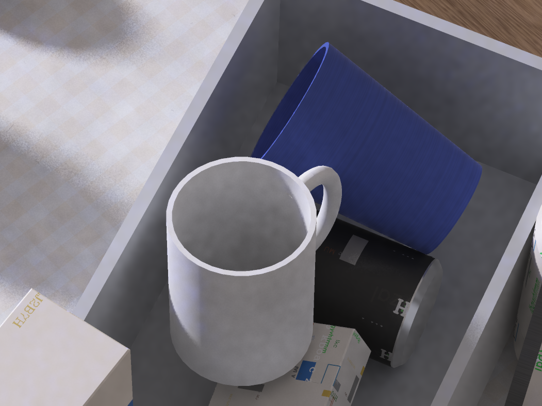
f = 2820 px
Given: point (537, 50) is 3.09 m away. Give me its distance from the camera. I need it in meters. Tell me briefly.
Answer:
3.09 m from the camera.
